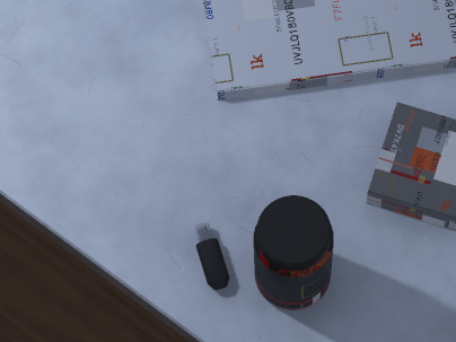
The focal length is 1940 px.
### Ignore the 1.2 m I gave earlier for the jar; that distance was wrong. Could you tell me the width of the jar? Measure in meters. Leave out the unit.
0.06

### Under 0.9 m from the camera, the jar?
No

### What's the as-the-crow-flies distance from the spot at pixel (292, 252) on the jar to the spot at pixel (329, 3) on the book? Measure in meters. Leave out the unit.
0.27

